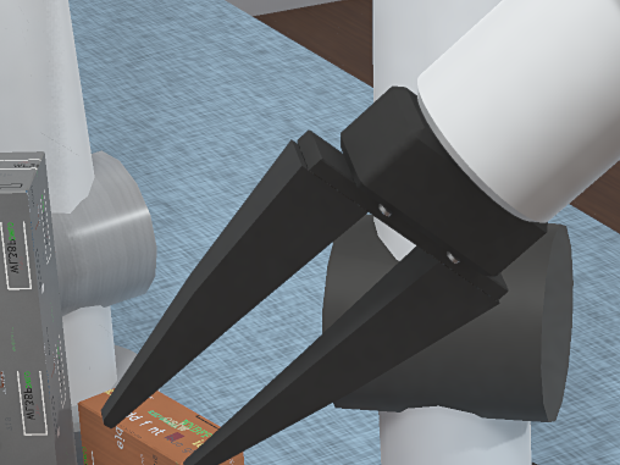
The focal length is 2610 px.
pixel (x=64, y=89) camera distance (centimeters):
151
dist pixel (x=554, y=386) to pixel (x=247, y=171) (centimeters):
65
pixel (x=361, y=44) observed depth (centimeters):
455
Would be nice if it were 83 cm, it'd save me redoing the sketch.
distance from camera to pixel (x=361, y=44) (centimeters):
455
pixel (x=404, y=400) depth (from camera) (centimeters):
136
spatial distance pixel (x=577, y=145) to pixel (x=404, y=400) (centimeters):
58
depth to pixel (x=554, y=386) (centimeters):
137
